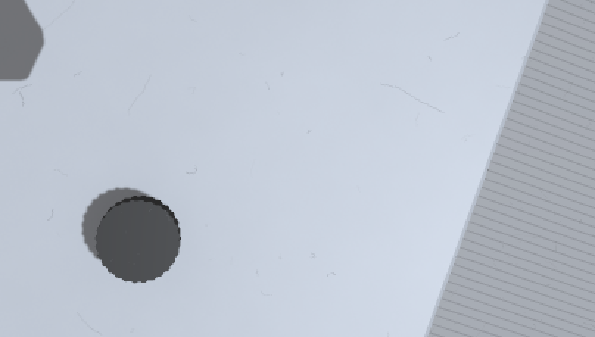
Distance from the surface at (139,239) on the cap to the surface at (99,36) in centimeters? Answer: 8 cm
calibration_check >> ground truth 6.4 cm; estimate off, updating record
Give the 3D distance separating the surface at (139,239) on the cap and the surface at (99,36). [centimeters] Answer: 6.4 cm
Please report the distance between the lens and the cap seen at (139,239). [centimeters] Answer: 31.7 cm
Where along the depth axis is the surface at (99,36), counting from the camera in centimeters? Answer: 32.5 cm
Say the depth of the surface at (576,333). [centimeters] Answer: 114.5 cm
